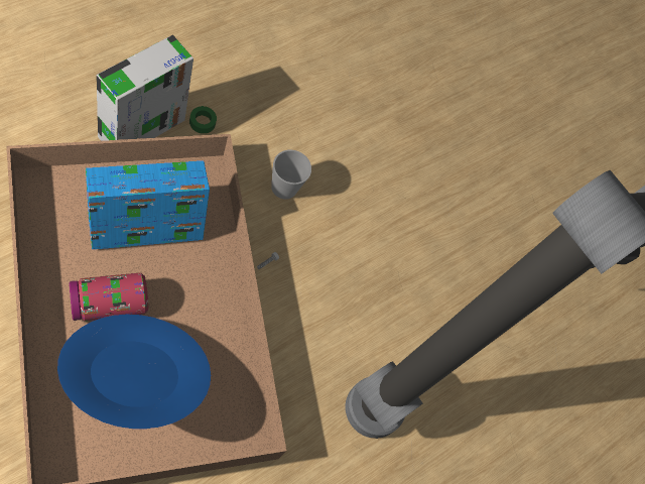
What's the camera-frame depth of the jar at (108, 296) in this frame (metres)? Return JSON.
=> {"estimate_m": 1.42}
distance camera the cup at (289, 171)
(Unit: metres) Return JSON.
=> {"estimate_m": 1.66}
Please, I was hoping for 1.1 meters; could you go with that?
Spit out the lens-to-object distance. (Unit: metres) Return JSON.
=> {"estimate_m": 1.66}
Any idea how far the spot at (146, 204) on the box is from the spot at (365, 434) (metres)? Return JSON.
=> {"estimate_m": 0.55}
